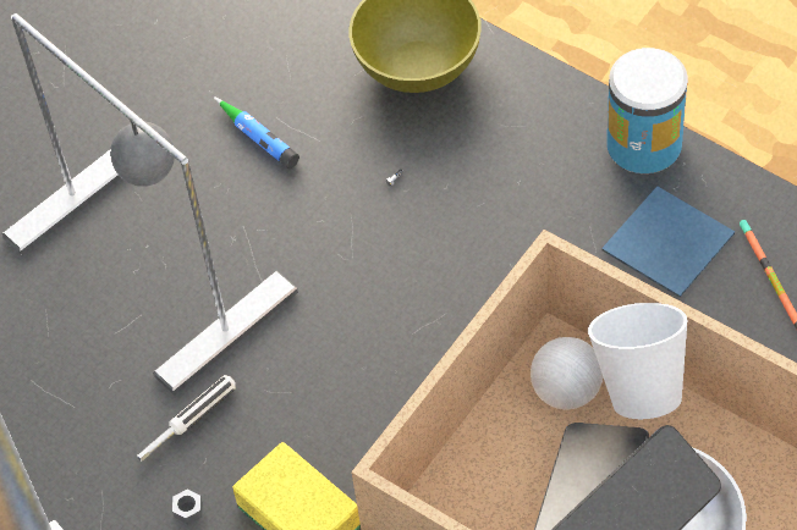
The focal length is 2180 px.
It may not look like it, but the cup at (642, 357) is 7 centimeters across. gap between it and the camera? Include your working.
True size ≈ 7.0 cm (your figure)
Opposite edges: (598, 360), (683, 360)
Apparent size = 683 − 598 = 85 px
Distance from the camera = focal length × true size ÷ apparent size = 2180 × 7.0 ÷ 85 = 179.5 cm
